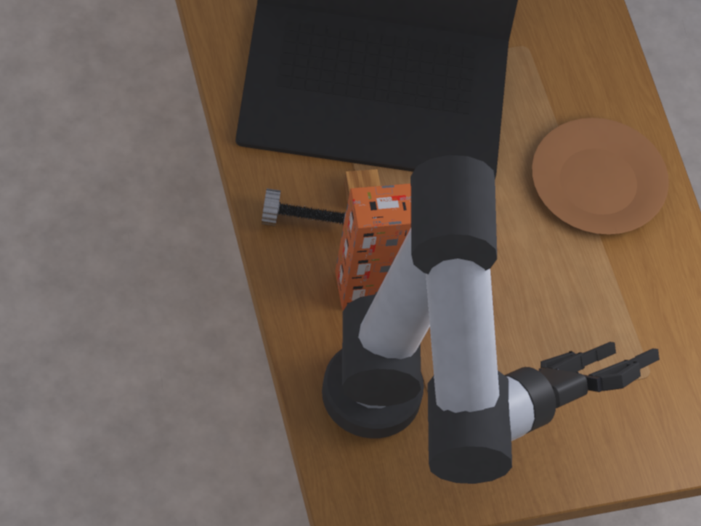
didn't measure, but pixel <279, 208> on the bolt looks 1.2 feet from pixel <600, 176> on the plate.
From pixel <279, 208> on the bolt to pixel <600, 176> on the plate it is 1.5 feet.
